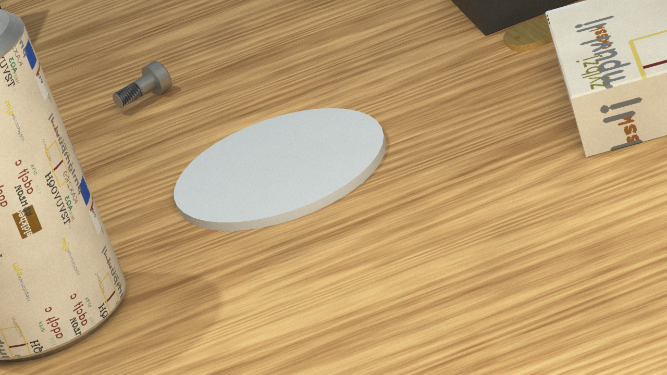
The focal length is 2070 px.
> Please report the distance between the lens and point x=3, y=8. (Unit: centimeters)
113.9 centimetres.
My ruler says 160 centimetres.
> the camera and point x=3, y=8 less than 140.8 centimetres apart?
No.
